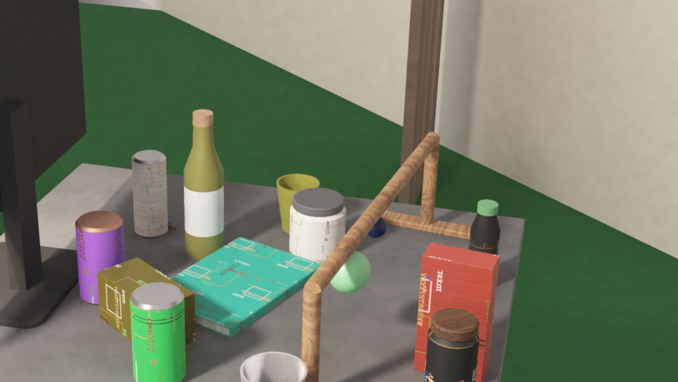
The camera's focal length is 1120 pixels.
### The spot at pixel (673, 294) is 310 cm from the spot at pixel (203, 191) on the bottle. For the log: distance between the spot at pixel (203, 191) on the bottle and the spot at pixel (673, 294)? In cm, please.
310

